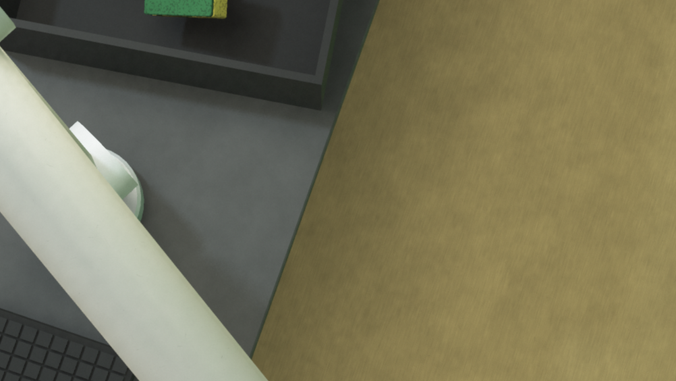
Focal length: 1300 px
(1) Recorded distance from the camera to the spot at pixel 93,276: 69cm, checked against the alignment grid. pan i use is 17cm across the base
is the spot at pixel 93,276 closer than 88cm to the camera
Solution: yep
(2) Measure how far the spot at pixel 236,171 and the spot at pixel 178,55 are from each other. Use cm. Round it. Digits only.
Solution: 13
